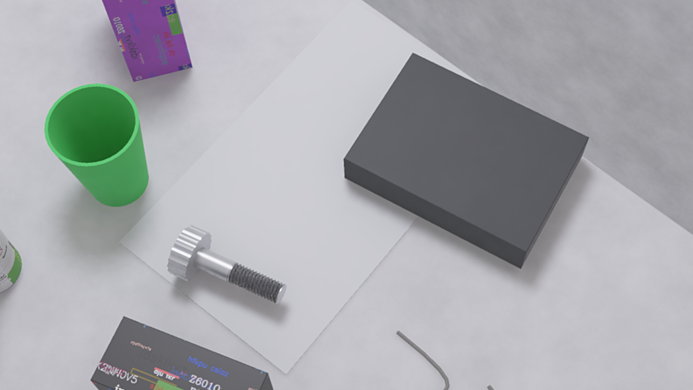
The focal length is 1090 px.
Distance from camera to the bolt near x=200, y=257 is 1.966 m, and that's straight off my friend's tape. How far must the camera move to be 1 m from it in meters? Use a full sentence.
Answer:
It works out to 0.966 m.
